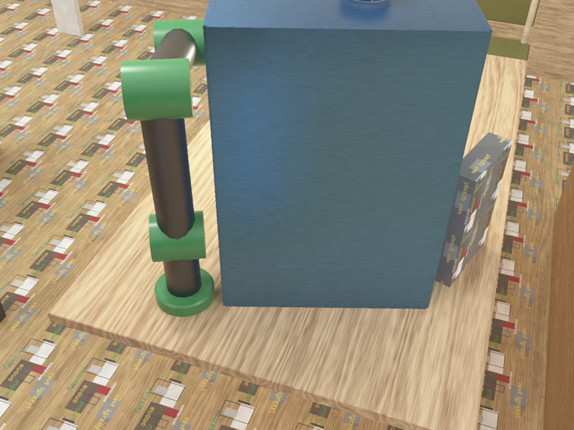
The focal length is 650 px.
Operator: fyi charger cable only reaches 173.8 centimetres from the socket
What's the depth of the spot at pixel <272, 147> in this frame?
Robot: 114.4 centimetres
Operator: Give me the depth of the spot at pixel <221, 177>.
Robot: 118.7 centimetres
